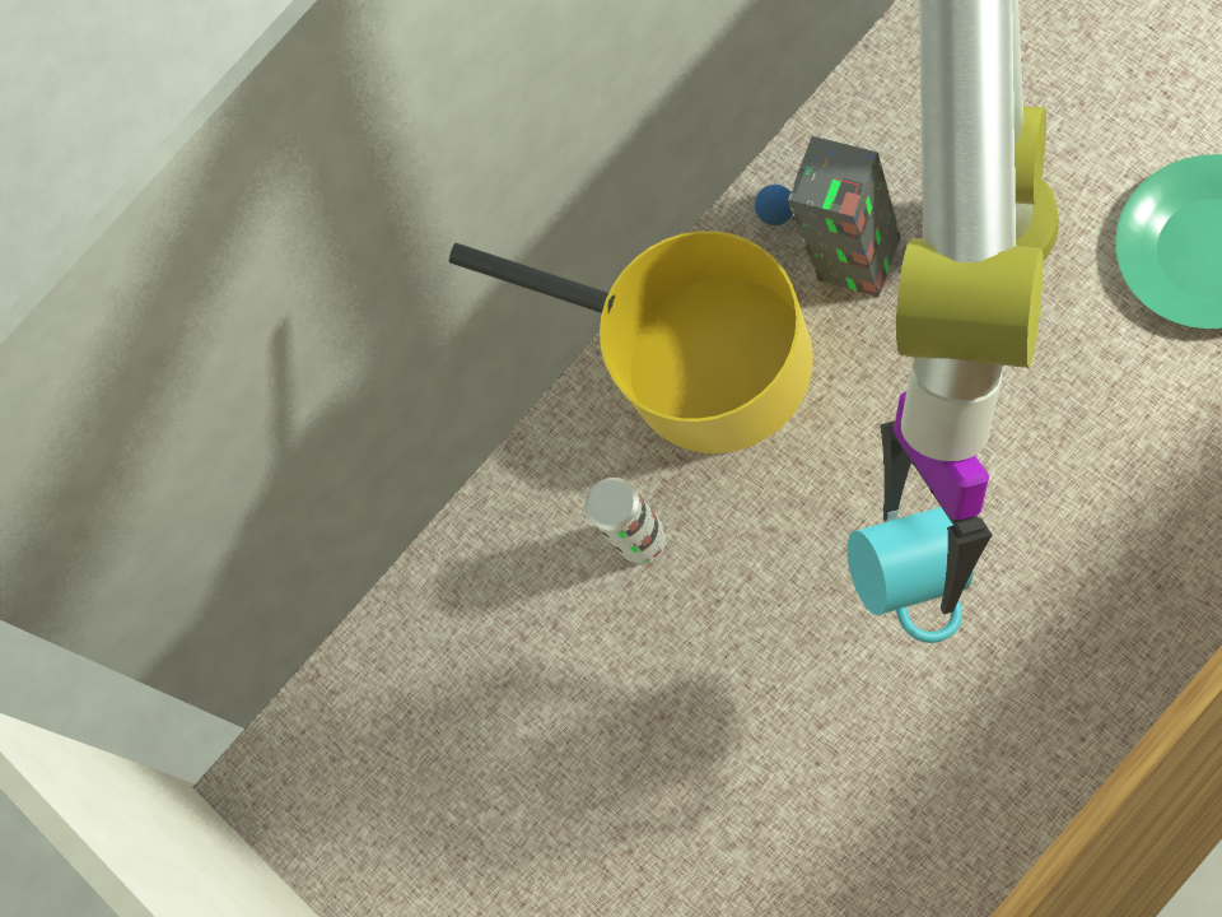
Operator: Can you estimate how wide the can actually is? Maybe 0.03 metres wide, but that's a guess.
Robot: 0.05 metres
